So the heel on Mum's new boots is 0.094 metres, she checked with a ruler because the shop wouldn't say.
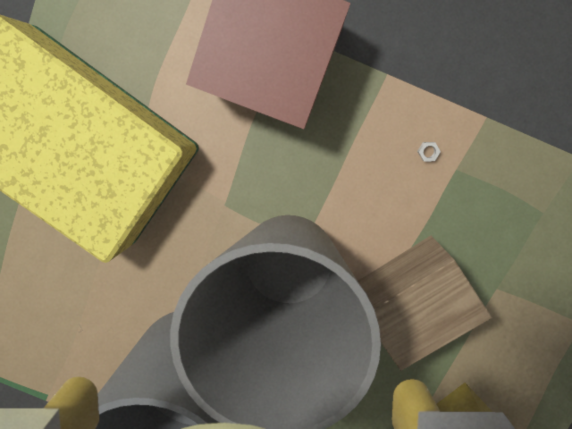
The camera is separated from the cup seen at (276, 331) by 0.254 metres.
